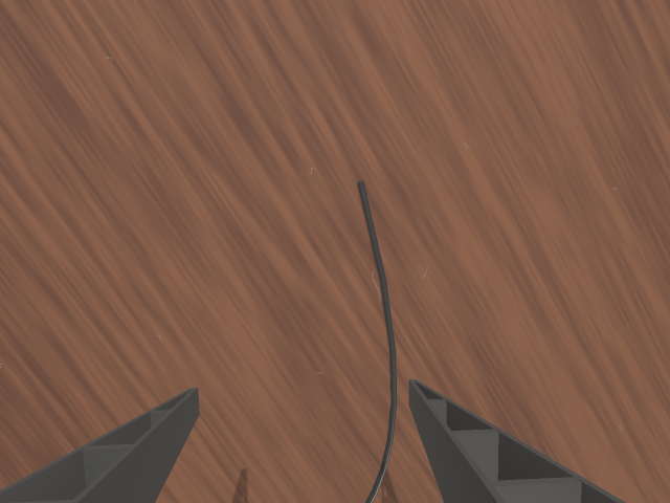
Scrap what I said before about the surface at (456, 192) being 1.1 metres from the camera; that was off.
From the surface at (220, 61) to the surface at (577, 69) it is 0.216 metres.
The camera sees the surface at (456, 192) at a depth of 0.224 metres.
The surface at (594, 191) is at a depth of 0.23 metres.
